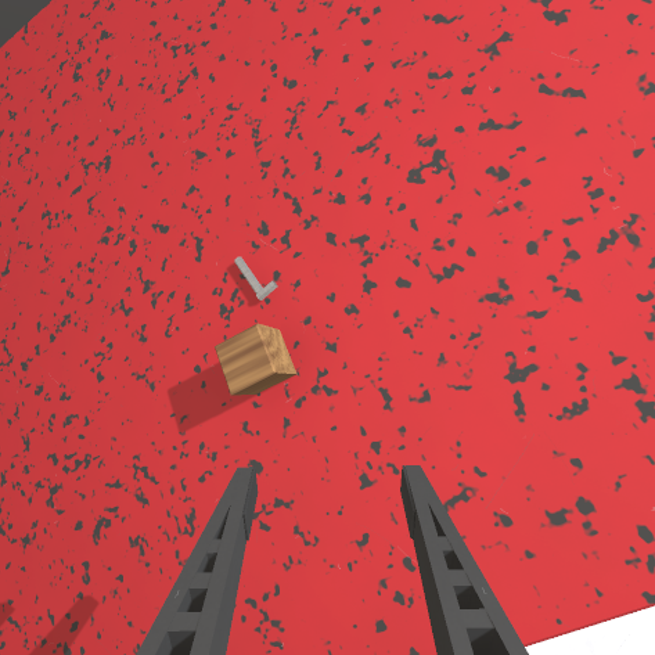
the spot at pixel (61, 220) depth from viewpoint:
35cm.
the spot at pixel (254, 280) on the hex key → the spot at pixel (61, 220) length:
20cm.
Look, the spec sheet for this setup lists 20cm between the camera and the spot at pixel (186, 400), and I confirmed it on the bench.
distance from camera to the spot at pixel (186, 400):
20cm.
